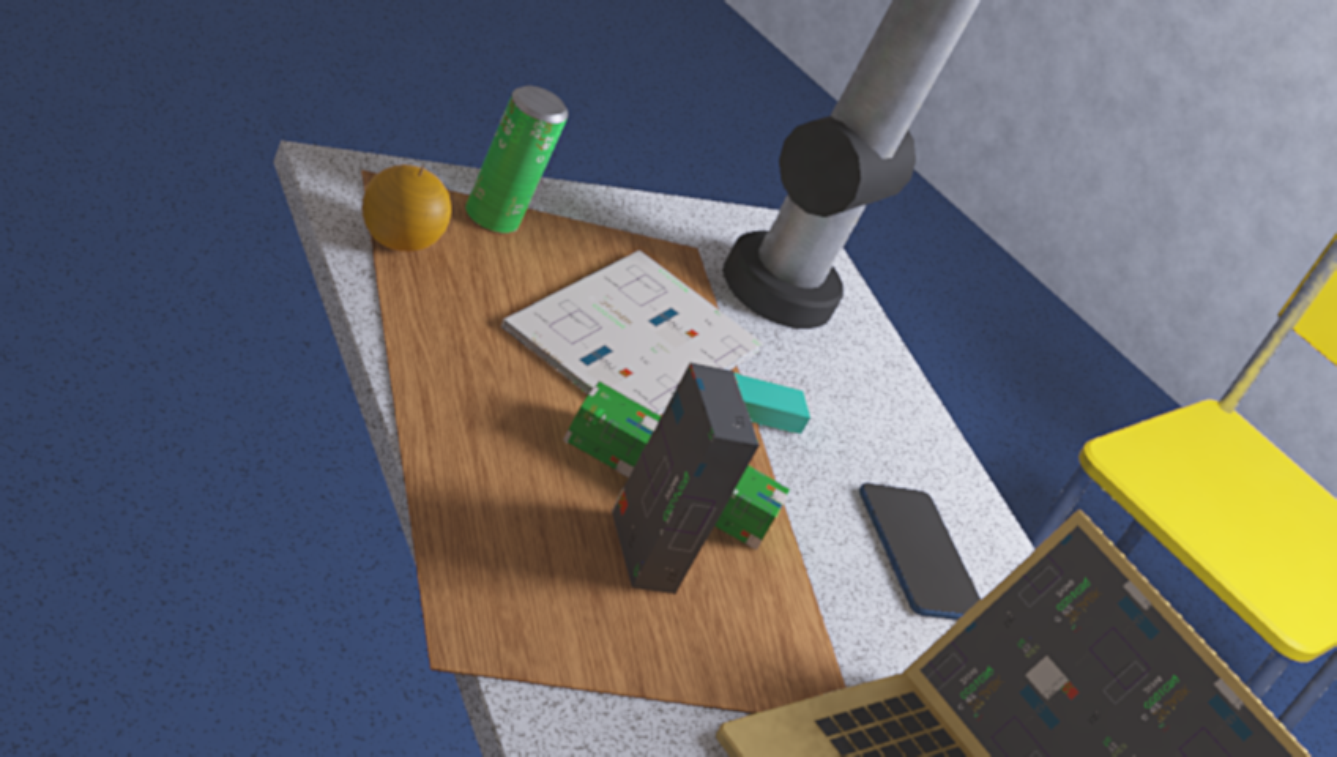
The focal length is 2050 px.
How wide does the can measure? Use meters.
0.05 m

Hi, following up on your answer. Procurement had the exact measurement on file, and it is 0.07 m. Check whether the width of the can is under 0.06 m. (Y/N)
N

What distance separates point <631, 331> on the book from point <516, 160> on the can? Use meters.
0.26 m

